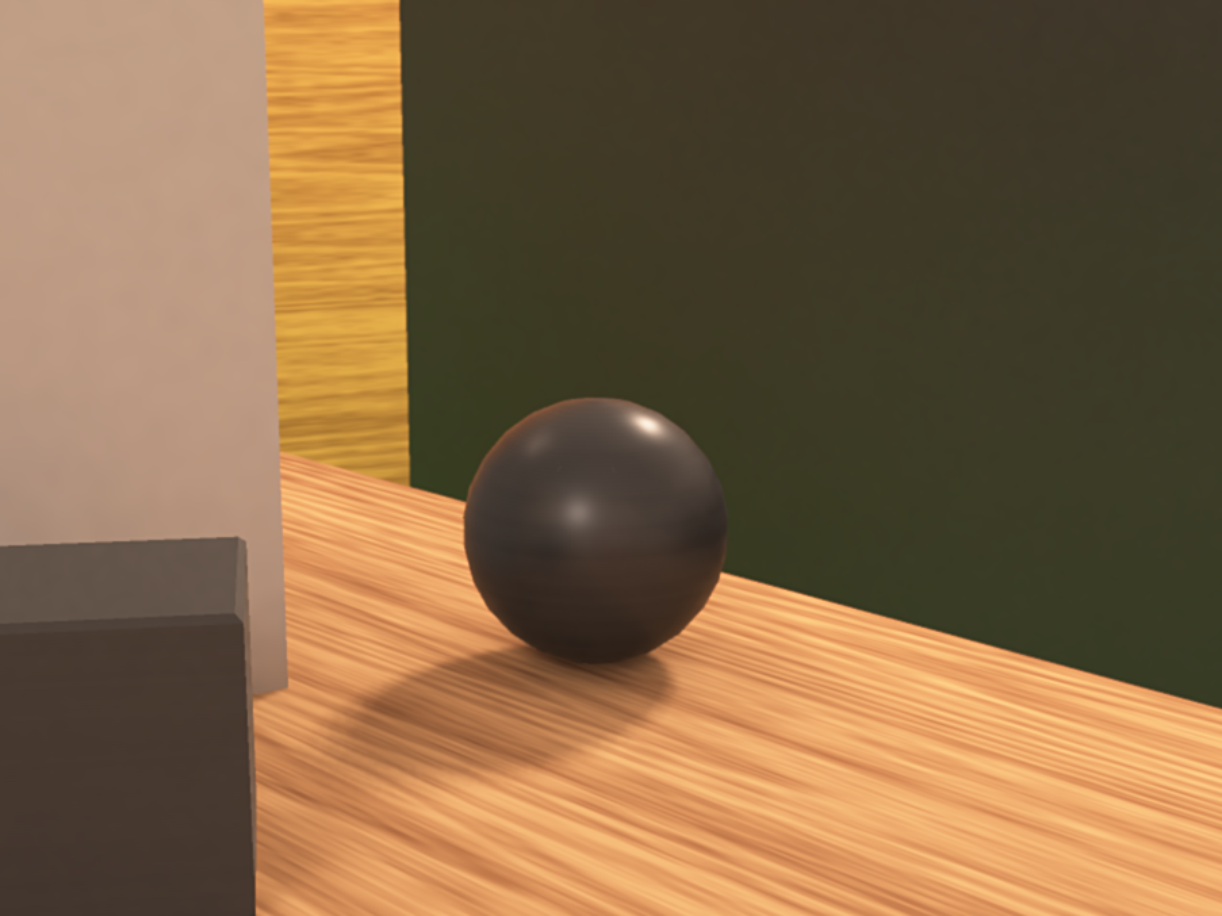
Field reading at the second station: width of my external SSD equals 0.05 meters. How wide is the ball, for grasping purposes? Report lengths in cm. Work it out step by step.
Distance: about 37.4 cm
Opposite edges: (463, 530), (727, 530)
Size in the image = 727 - 463 = 264 px
Focal length: about 2060 px
Real size = distance * size in the image / focal length = 37.4 * 264 / 2060 = 4.8 cm
